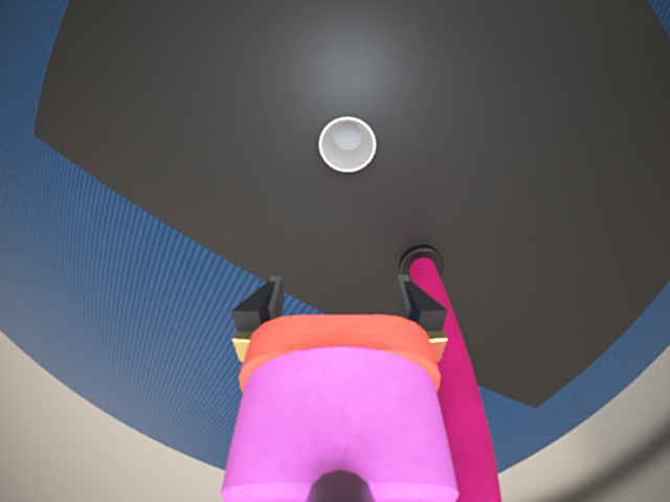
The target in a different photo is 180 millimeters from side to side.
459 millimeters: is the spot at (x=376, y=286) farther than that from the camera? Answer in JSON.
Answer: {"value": true}
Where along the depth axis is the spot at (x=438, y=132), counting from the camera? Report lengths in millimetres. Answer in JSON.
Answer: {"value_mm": 486}
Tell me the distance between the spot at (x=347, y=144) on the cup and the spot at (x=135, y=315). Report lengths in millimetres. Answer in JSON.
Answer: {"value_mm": 2211}
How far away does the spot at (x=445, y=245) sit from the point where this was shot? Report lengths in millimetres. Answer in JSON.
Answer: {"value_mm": 591}
